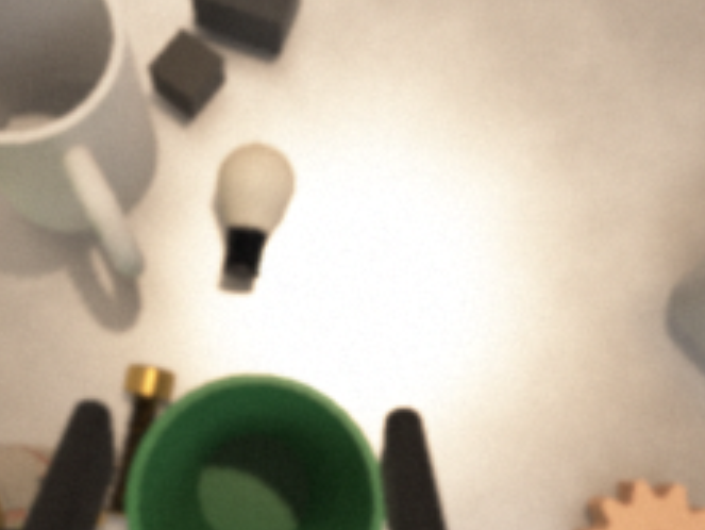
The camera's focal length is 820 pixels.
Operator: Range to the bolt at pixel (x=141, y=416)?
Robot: Depth: 11.5 inches.
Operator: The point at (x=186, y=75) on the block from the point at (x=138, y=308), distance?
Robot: It comes to 3.7 inches.
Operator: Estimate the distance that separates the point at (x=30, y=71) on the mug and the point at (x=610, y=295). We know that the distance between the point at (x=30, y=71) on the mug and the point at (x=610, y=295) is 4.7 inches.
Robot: It comes to 4.7 inches.
